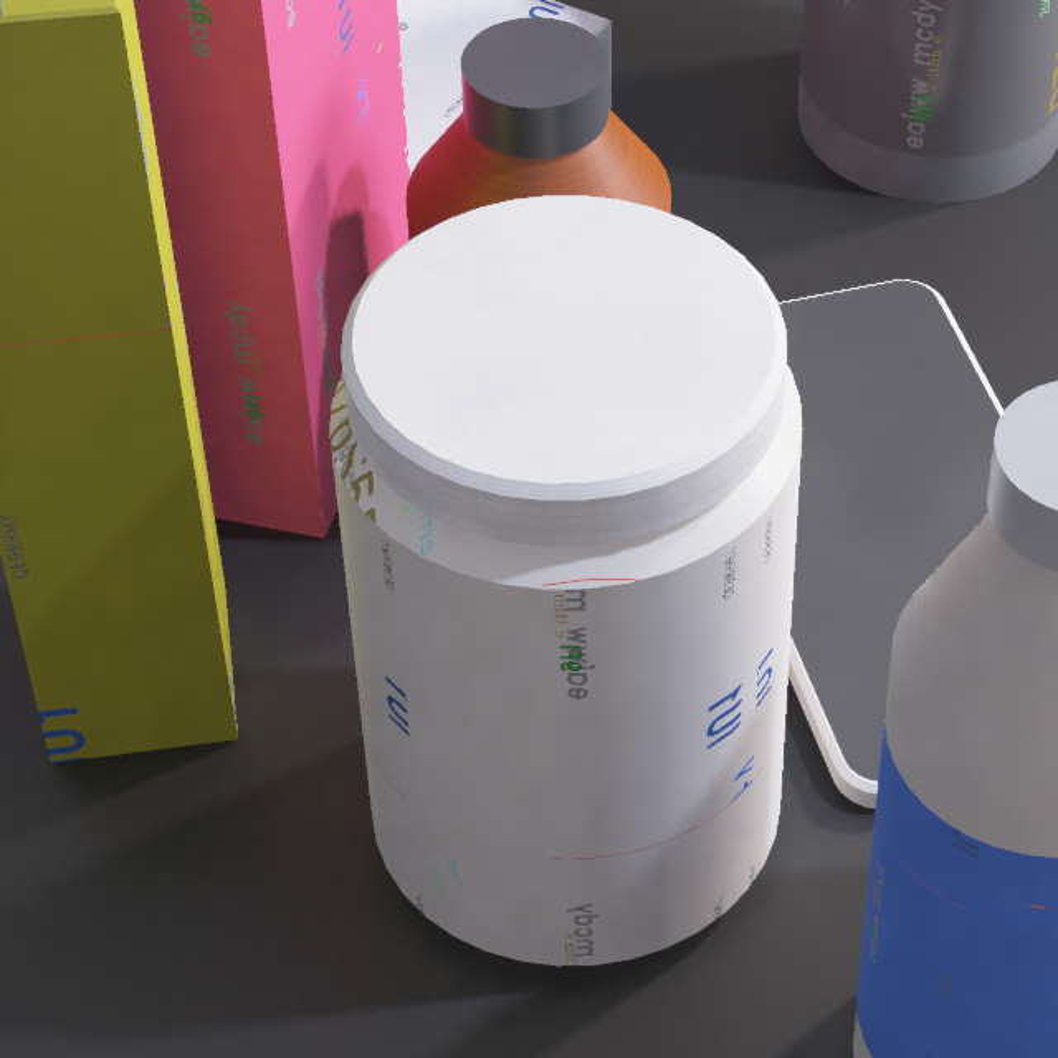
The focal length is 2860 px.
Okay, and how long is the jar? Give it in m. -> 0.15
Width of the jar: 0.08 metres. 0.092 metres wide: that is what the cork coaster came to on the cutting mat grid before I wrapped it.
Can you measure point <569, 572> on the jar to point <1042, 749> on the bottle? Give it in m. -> 0.086
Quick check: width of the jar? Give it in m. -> 0.08
